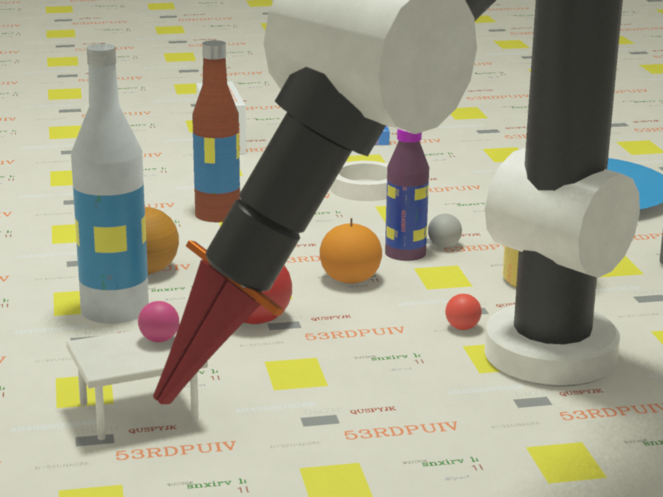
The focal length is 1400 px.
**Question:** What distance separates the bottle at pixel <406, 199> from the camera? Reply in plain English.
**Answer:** The camera is 5.5 ft from the bottle at pixel <406, 199>.

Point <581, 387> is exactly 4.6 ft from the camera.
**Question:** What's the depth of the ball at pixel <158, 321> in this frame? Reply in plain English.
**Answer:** Depth: 4.3 ft.

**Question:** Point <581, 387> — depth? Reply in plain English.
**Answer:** The depth is 4.6 ft.

